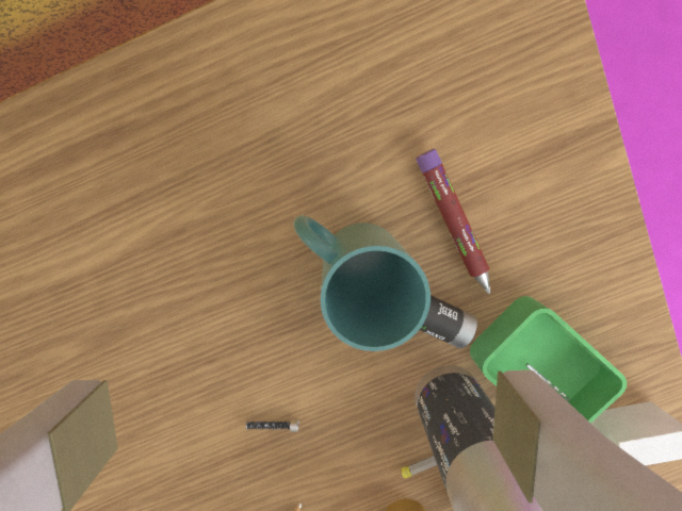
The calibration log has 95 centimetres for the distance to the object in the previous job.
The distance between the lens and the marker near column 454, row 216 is 34.9 centimetres.
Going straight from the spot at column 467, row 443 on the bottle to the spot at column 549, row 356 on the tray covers 15.5 centimetres.
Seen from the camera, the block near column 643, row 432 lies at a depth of 37.3 centimetres.
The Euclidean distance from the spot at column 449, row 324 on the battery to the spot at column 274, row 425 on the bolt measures 19.4 centimetres.
